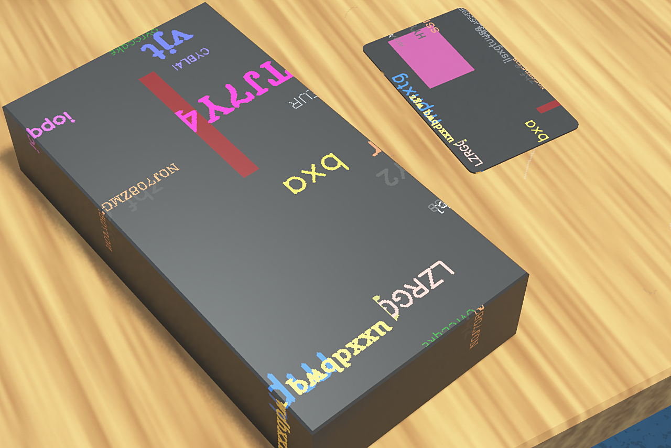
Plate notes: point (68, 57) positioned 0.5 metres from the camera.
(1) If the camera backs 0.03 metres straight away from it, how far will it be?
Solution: 0.53 metres
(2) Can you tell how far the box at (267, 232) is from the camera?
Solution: 0.394 metres
